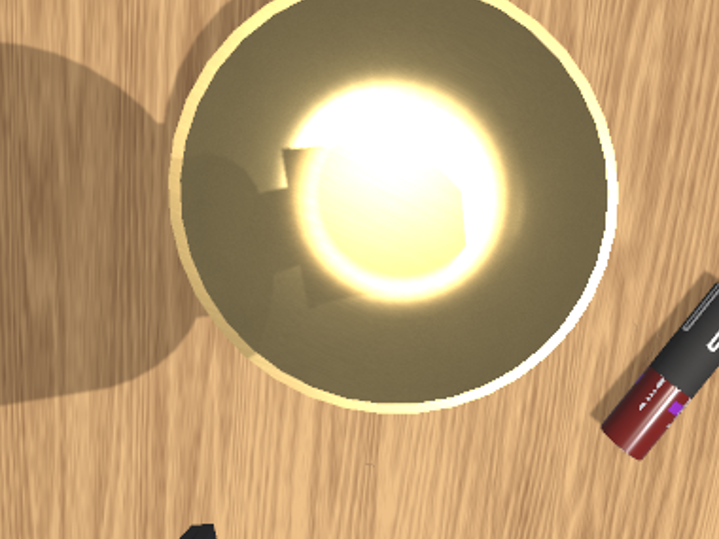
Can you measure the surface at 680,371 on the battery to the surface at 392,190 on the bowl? 0.112 metres
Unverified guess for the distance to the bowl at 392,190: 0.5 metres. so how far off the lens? 0.23 metres
